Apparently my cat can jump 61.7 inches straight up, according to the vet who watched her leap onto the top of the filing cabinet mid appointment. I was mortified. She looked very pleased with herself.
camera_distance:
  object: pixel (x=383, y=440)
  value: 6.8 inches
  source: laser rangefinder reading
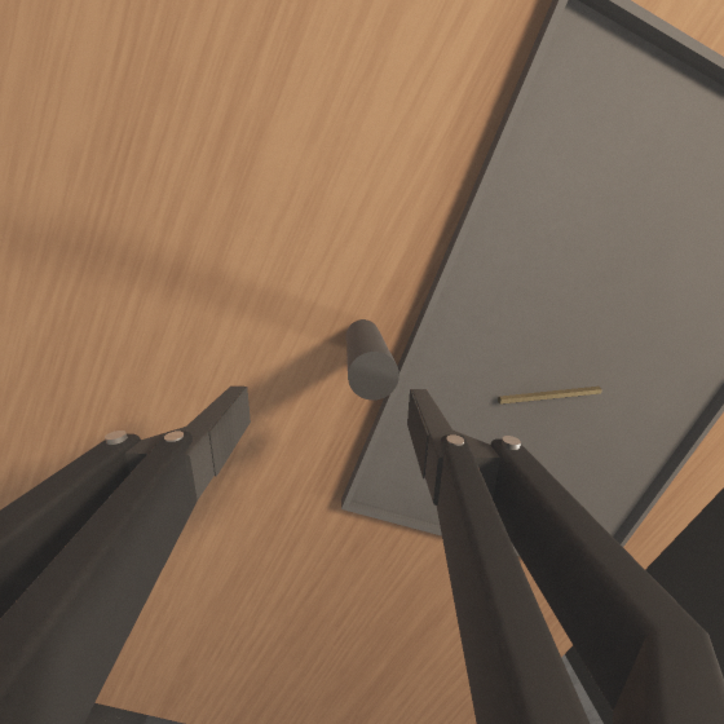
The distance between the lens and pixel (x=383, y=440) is 6.8 inches.
